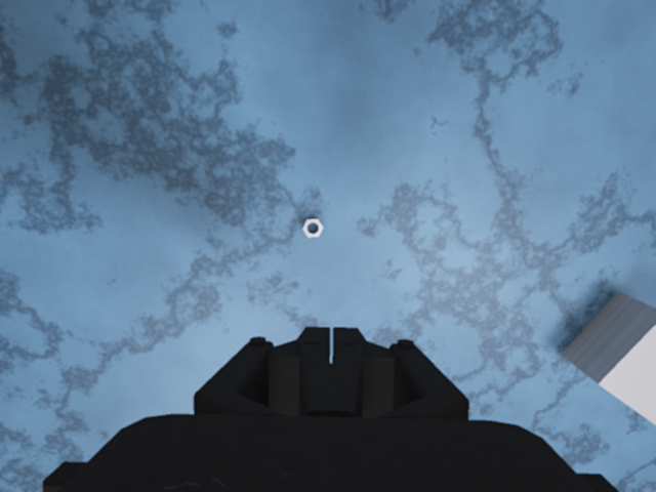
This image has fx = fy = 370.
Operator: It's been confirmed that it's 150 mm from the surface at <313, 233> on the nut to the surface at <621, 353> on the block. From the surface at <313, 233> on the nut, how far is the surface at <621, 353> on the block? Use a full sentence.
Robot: The Euclidean distance from the surface at <313, 233> on the nut to the surface at <621, 353> on the block measures 150 mm.
